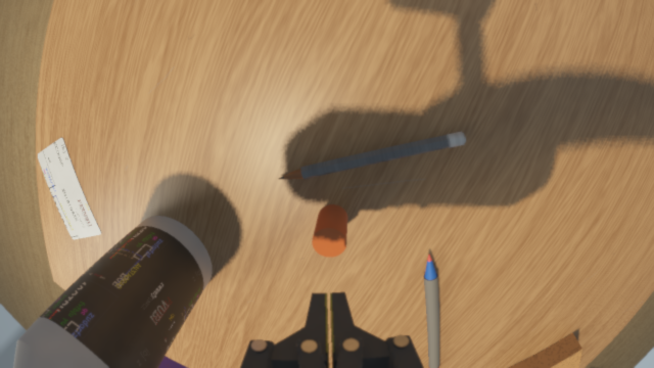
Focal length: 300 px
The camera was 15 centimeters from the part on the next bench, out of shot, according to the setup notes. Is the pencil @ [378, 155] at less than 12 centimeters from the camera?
no

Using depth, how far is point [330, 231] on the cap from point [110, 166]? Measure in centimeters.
16 centimeters

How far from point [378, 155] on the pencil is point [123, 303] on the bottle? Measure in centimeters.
14.7 centimeters

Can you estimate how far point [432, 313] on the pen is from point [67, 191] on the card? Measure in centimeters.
30.1 centimeters

